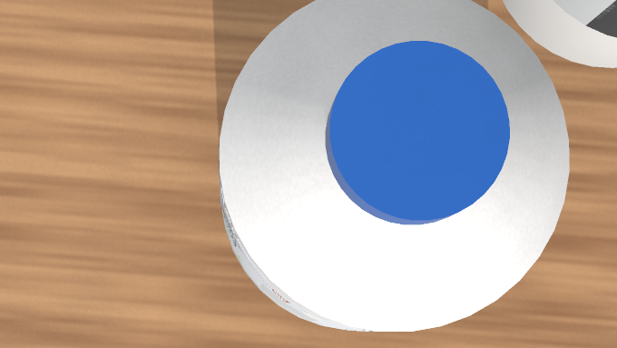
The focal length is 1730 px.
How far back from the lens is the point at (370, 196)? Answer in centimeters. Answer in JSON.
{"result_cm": 28.6}
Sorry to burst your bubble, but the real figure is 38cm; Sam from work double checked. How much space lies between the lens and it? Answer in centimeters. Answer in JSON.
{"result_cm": 38}
